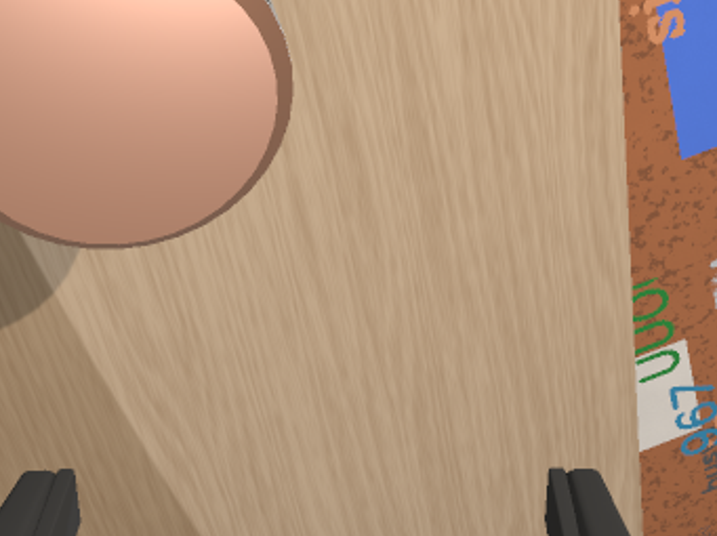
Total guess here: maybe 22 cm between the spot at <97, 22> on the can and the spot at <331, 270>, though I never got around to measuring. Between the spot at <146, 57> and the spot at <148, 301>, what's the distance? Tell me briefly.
Somewhere around 18 cm.
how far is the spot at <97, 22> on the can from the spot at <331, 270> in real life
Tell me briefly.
Straight line: 19.5 cm.
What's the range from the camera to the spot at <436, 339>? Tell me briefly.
It's about 45.8 cm away.
